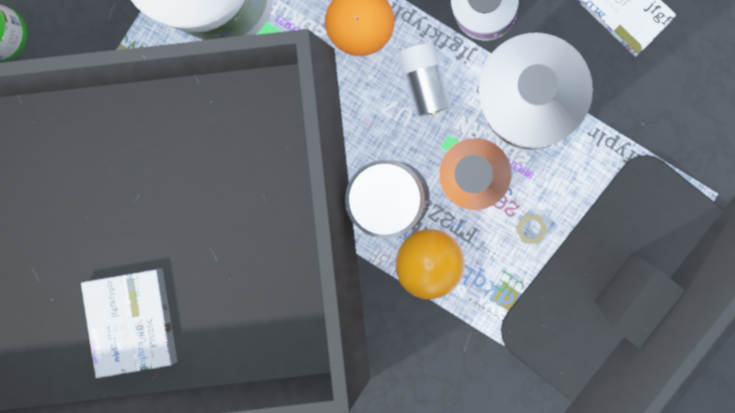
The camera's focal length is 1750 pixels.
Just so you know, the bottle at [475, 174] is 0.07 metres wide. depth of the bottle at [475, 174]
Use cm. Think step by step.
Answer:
Actual size = 7.0 cm (as stated)
Opposite edges: (439, 174), (510, 174)
Apparent size = 510 - 439 = 71 px
Distance = focal length × actual size / apparent size = 1750 × 7.0 / 71 = 172.5 cm
